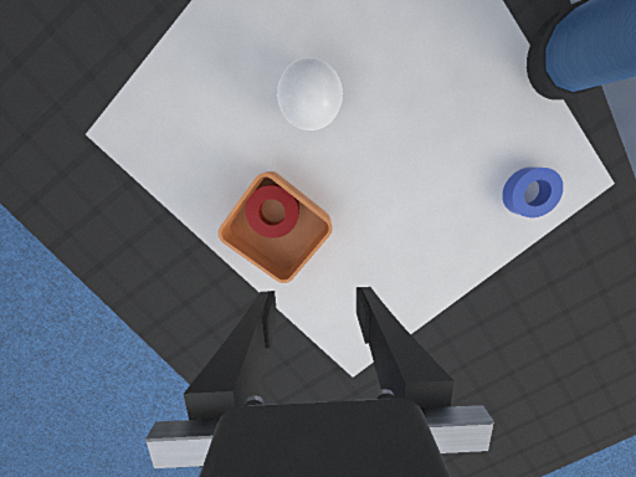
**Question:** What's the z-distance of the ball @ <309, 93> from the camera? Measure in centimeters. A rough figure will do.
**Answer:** 26 cm.

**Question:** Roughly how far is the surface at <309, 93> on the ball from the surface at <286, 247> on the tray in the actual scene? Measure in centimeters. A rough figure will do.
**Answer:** 19 cm.

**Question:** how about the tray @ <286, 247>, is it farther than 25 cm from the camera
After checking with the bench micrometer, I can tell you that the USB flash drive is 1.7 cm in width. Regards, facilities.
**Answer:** Yes.

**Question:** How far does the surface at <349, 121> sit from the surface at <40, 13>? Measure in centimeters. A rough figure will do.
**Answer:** 35 cm.

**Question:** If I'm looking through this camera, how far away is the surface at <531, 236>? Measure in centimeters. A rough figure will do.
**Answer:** 37 cm.

